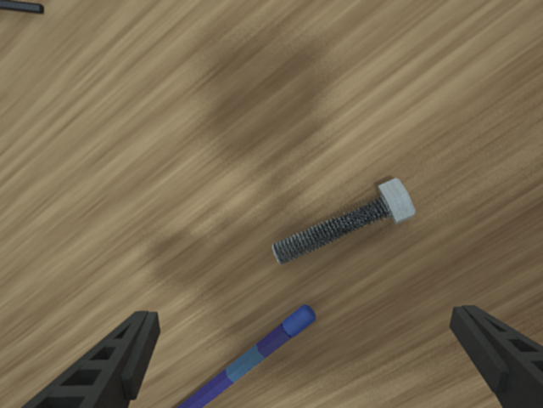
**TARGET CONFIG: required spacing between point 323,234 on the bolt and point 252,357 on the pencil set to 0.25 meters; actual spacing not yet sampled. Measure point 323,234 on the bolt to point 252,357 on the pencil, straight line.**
0.07 meters

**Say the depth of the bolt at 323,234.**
0.153 meters

